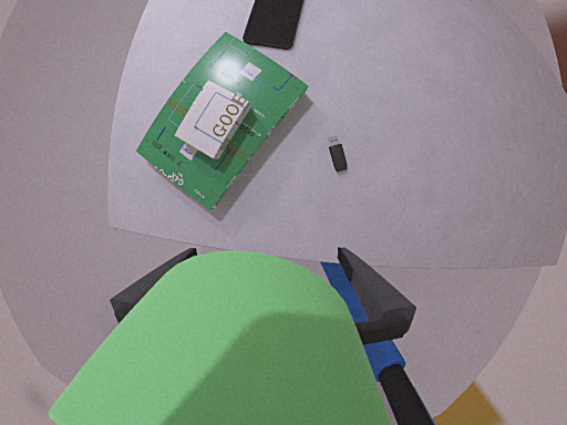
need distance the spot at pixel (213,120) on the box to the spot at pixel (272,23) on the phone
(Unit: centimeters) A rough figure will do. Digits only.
18
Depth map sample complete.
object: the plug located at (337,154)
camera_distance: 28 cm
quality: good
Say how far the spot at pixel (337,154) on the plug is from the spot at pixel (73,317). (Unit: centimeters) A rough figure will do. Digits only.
283
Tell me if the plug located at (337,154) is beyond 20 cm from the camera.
yep
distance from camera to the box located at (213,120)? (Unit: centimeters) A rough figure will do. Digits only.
21
